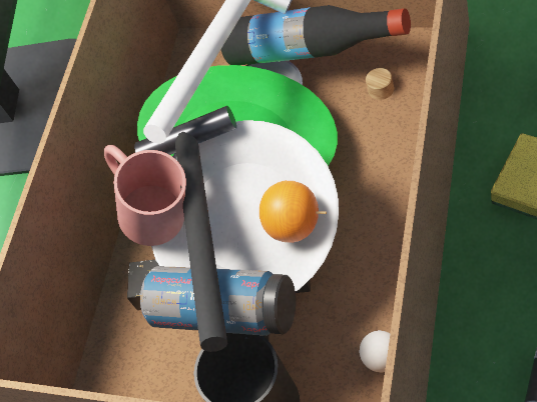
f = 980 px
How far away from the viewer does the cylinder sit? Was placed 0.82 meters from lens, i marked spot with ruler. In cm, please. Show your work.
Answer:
Depth ~ 82.0 cm (your figure)
Answer: 82.0 cm
